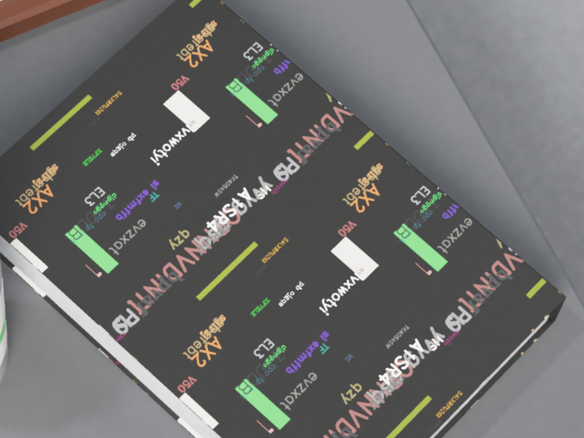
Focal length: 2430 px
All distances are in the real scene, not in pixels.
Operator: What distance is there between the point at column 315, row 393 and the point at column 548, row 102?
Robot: roughly 28.6 in
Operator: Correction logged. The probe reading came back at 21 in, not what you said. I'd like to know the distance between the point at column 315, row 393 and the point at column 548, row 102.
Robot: 21 in
